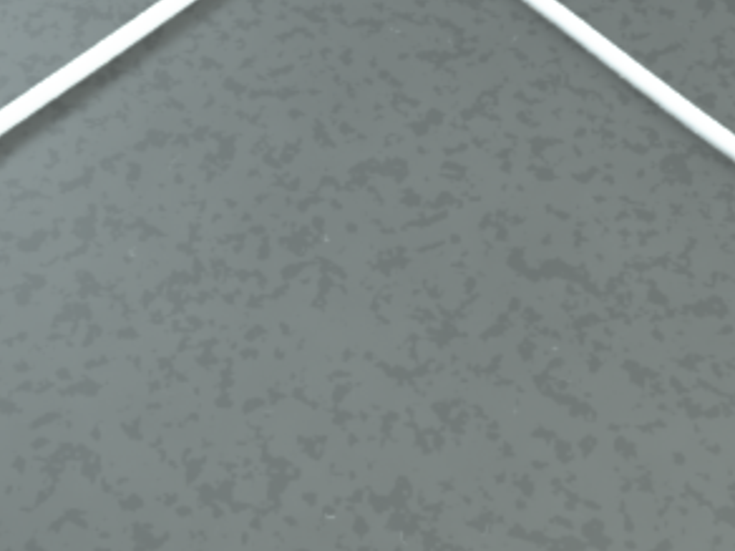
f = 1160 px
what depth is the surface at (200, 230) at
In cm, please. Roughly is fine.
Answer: 33 cm
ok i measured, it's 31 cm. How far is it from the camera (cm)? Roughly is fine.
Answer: 31 cm
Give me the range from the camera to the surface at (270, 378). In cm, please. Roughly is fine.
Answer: 28 cm
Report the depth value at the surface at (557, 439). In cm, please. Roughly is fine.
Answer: 28 cm
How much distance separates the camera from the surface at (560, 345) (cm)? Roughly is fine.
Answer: 30 cm
